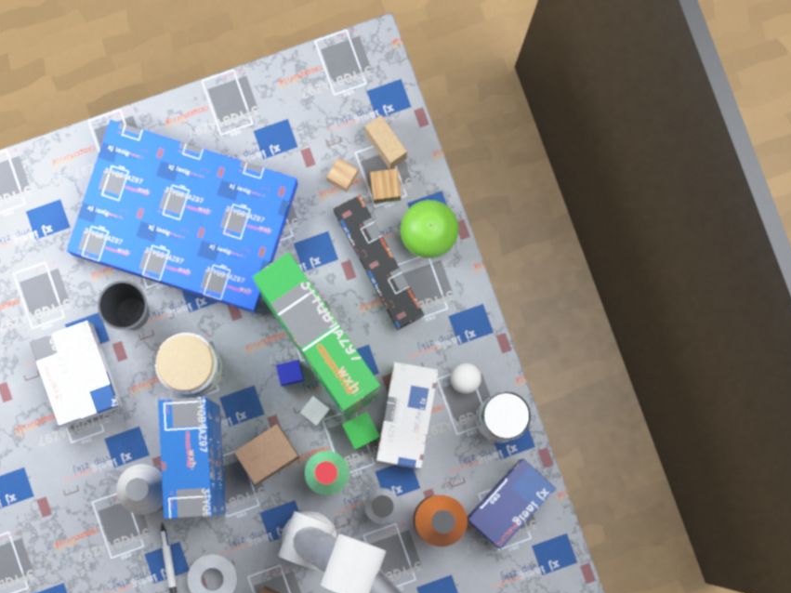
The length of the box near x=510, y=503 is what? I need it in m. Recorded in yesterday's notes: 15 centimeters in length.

0.15 meters

